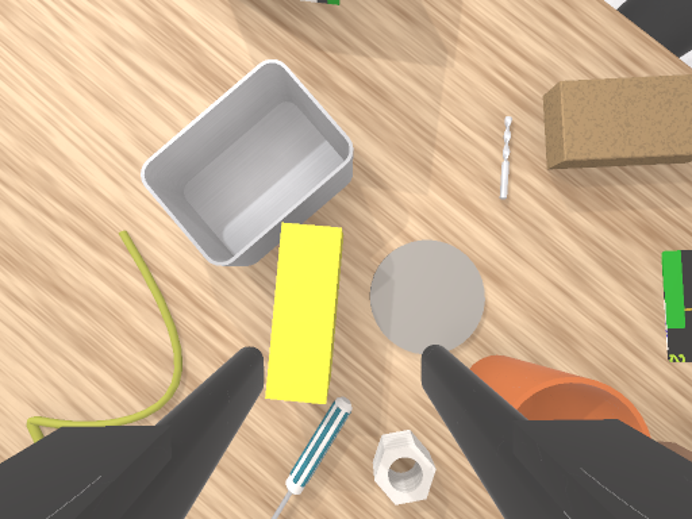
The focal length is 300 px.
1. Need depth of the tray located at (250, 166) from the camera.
~23.7 cm
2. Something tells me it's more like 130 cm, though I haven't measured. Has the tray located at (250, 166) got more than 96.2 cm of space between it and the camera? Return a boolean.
false
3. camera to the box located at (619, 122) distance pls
~21.5 cm
